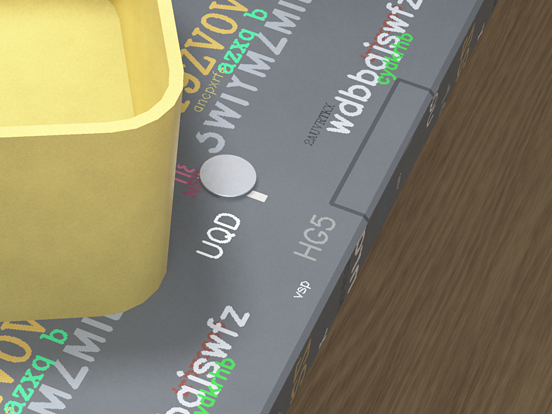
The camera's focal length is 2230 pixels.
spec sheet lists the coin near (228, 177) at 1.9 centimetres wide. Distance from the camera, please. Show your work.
Real size ≈ 1.9 cm (your figure)
Endpoints: (199, 174), (255, 180)
Size in the image = sqrt((255 - 199)^2 + (180 - 174)^2) = 56 px
Distance = focal length * real size / size in the image = 2230 * 1.9 / 56 = 75.7 cm
